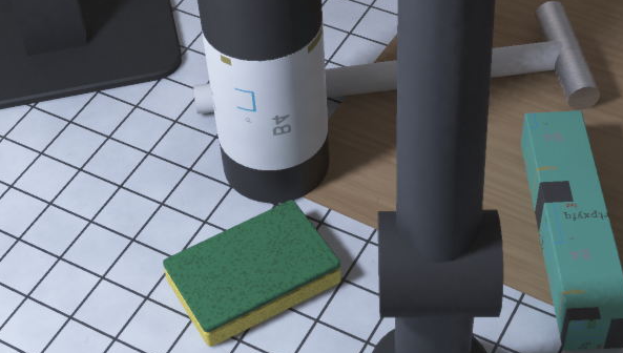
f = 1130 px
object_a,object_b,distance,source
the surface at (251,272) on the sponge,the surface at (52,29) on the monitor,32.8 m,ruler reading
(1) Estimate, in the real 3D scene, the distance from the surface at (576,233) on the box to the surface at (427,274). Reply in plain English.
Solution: The distance is about 22.4 cm.
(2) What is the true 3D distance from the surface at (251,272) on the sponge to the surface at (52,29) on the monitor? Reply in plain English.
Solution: Roughly 32.8 cm. The 32.8 m figure must have the wrong number or unit.
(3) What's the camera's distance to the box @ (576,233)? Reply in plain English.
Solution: Somewhere near 82.8 cm.
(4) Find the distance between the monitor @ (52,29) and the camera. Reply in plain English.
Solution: The depth is 101.1 cm.
